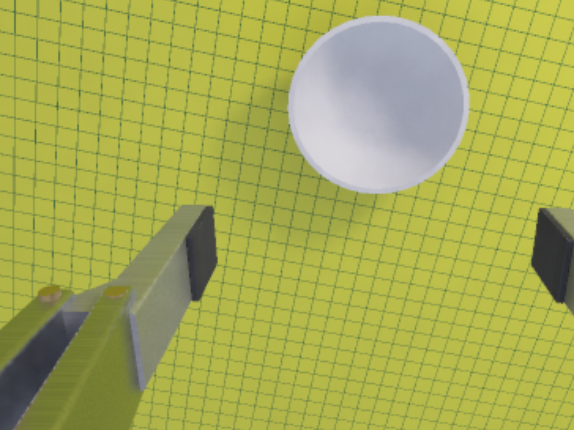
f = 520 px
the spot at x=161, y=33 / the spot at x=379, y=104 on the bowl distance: 127 mm.
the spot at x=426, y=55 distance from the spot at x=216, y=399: 279 mm.
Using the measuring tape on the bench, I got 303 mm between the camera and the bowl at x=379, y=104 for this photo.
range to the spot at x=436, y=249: 343 mm.
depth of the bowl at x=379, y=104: 303 mm.
